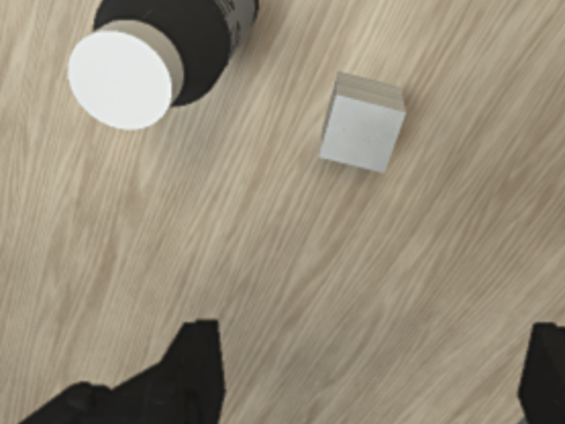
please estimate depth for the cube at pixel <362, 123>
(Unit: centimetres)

approximately 25.4 cm

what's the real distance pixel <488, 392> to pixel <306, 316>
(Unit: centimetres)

approximately 14.9 cm

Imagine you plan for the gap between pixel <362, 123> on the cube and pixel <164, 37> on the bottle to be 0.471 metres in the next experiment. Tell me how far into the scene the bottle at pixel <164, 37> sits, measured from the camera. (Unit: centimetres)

approximately 16.5 cm

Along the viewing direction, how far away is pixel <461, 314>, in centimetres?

approximately 35.6 cm

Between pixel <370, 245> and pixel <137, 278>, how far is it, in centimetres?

approximately 15.3 cm

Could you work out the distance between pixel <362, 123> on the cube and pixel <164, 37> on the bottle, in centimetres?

approximately 11.5 cm

